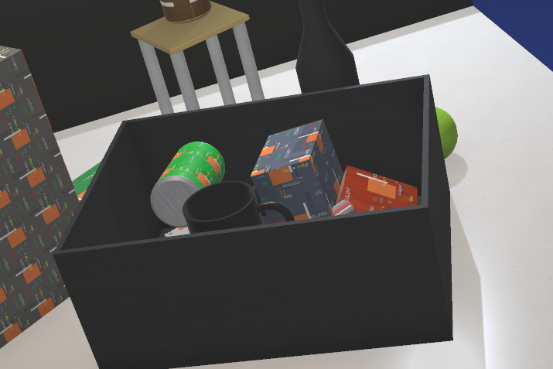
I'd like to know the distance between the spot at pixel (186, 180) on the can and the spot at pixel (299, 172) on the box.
Close to 14.1 centimeters.

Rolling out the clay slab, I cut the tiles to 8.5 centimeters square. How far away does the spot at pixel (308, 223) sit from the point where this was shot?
It's roughly 107.6 centimeters from the lens.

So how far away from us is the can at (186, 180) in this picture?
123.7 centimeters or so.

